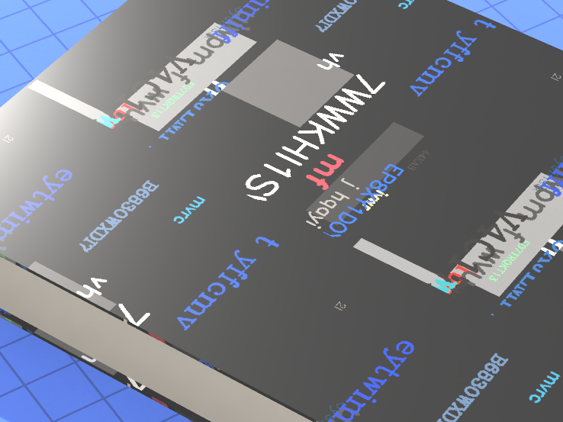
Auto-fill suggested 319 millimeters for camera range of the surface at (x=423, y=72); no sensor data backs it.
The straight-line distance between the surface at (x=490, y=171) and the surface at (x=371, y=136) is 29 millimeters.
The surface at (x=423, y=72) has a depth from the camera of 570 millimeters.
